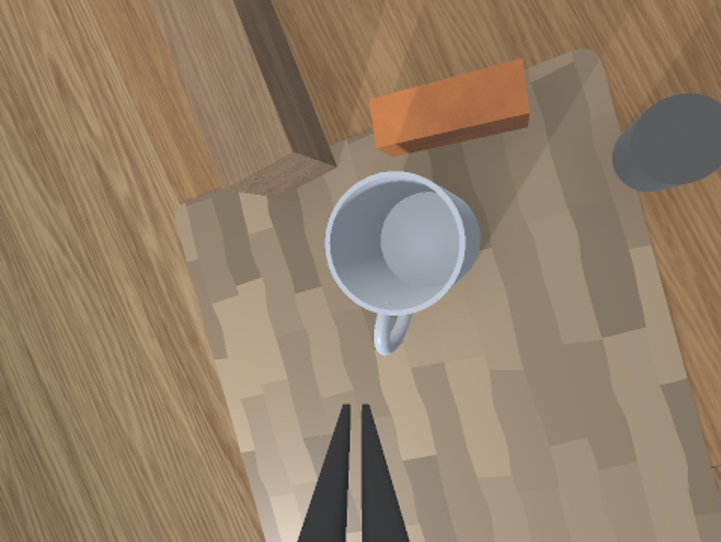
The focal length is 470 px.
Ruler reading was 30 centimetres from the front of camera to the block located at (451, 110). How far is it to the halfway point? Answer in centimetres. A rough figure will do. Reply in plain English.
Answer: That comes to 15 centimetres.
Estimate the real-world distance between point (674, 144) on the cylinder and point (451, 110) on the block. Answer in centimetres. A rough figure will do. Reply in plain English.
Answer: Straight line: 12 centimetres.
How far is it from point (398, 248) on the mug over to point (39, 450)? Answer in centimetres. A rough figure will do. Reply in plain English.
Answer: Straight line: 151 centimetres.
